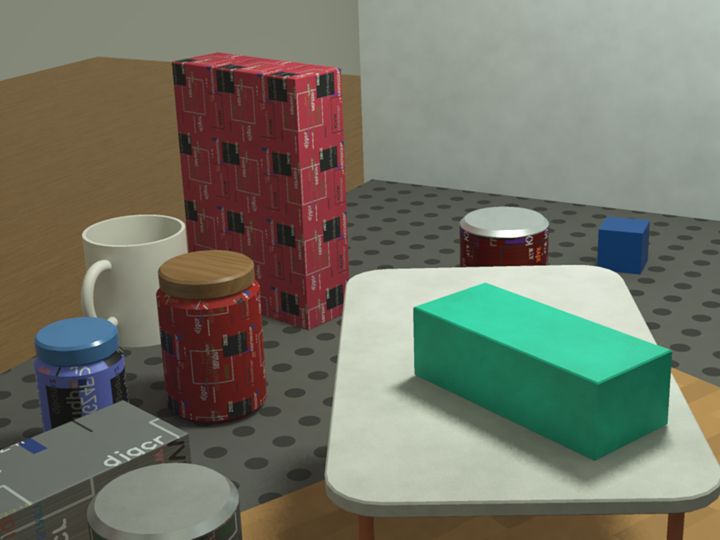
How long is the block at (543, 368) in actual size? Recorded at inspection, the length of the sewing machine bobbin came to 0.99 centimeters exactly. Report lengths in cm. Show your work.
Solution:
Depth: about 59.3 cm
Edges: (413, 325), (667, 418)
Size in the image = sqrt((667 - 413)^2 + (418 - 325)^2) = 270 px
Focal length: about 1170 px
Actual size = depth * size in the image / focal length = 59.3 * 270 / 1170 = 13.7 cm
